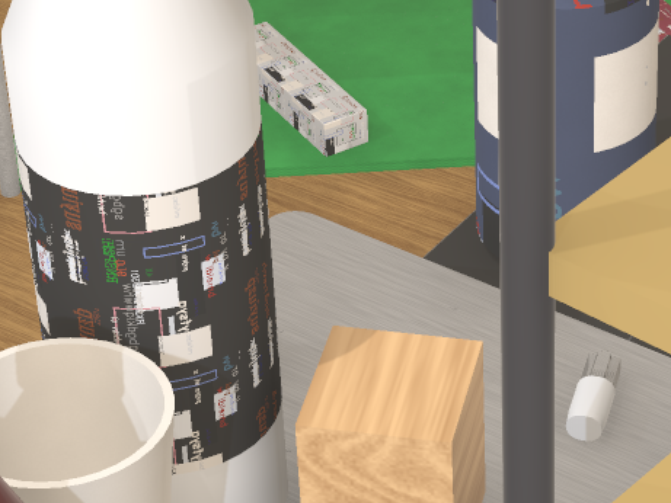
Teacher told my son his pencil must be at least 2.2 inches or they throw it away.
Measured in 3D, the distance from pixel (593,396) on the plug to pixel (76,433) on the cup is 7.5 inches.
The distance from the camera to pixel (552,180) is 31.7 inches.
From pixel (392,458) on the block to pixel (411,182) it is 64.9 inches.
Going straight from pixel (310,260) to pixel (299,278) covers 0.5 inches.
